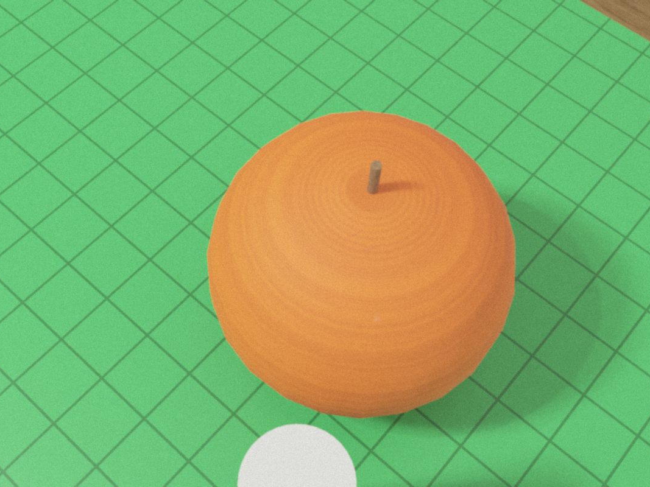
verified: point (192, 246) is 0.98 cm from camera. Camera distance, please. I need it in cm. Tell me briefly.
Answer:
About 25.8 cm, going by the photo. Is 0.98 cm a typo?
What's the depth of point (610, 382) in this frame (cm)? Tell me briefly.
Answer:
The camera is 24.1 cm from point (610, 382).
